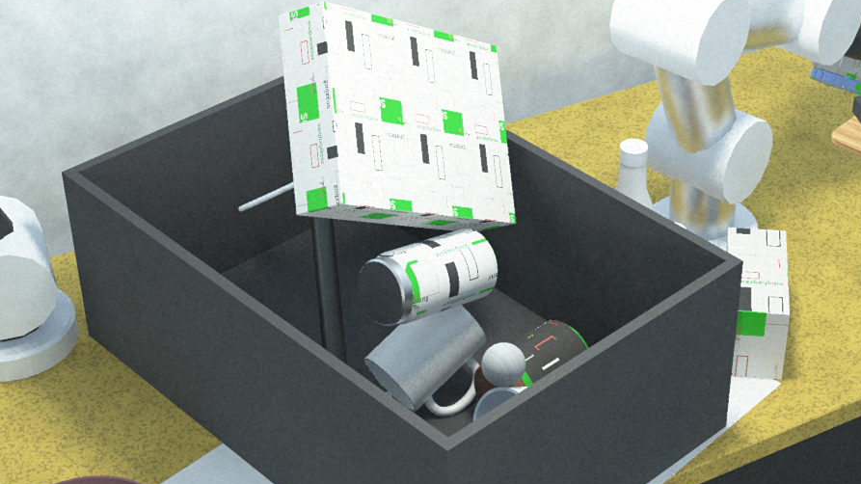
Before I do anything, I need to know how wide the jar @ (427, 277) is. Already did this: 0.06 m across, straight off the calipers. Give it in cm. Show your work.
Physical size: about 6.0 cm (as stated)
So the width is 6.0 cm.
